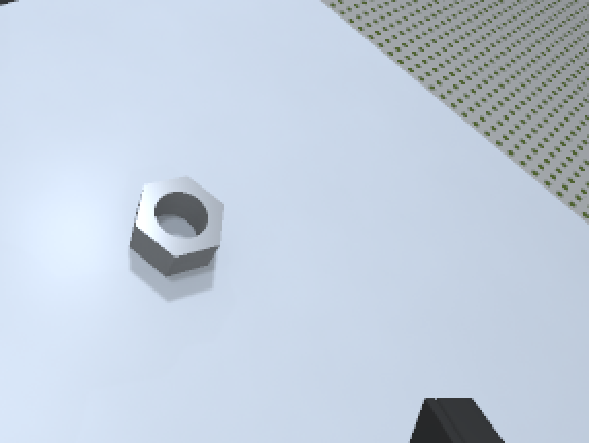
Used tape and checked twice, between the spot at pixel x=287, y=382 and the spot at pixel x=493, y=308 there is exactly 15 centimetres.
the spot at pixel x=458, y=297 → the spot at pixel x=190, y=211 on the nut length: 17.3 centimetres
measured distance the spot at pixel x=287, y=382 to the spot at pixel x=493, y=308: 15 centimetres
